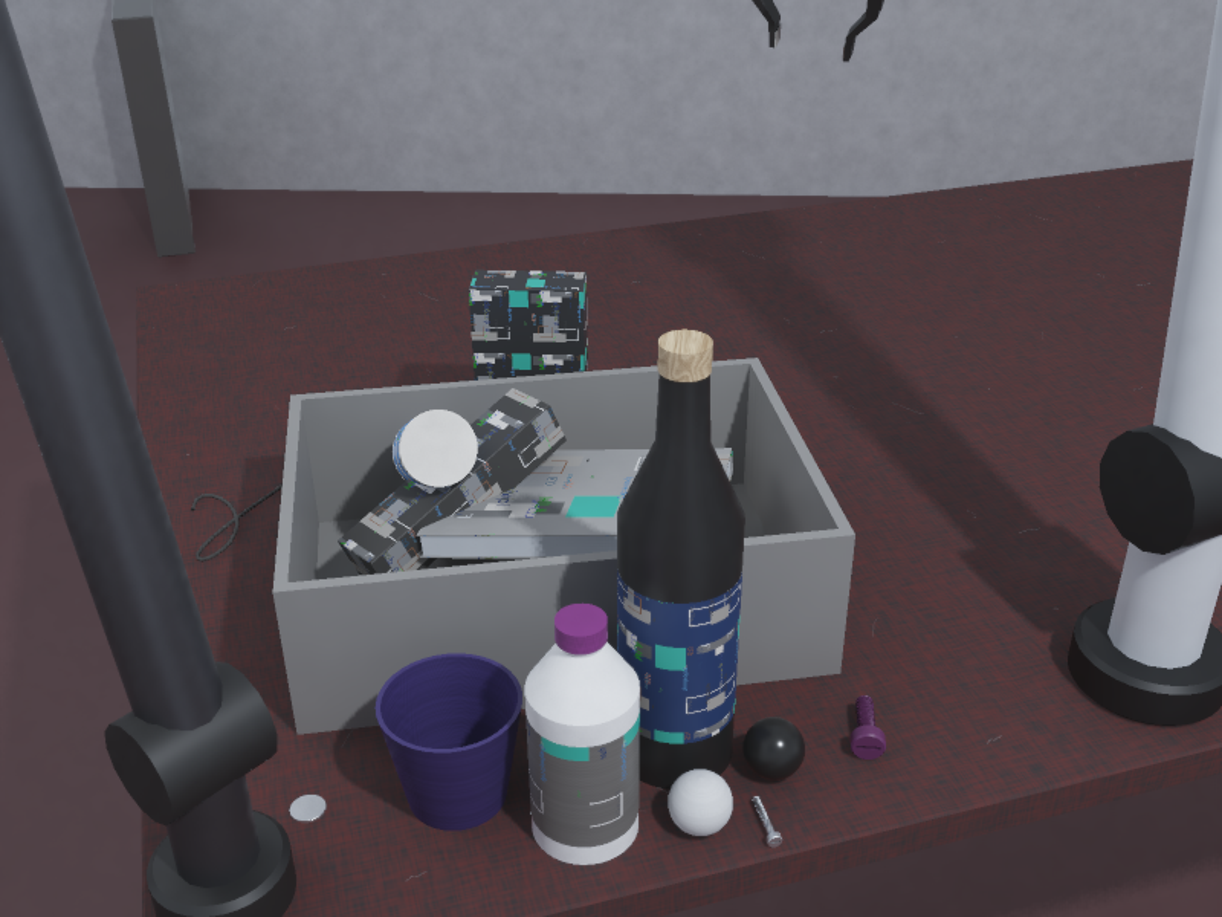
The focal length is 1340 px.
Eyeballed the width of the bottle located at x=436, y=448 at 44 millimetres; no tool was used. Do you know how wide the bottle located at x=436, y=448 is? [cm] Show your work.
Distance ≈ 95.6 cm
Opposite edges: (393, 448), (477, 448)
Size in pixels = 477 - 393 = 84 px
Real size = distance · size in pixels / focal length = 95.6 · 84 / 1340 = 6.0 cm
